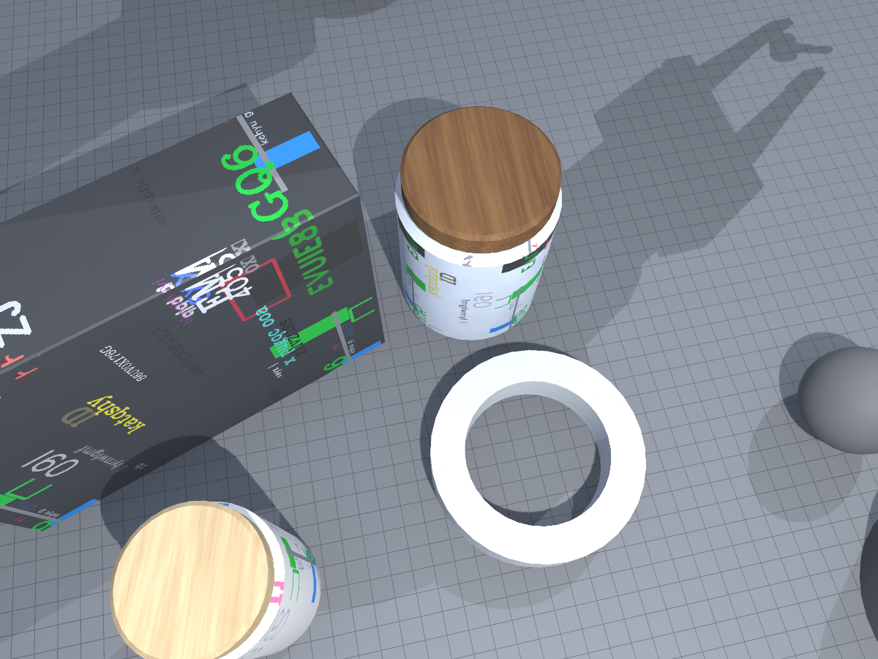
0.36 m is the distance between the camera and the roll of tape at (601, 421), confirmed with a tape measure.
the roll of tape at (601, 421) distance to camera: 0.36 m.
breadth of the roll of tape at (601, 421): 0.11 m.
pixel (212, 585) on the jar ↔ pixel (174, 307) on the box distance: 0.1 m.
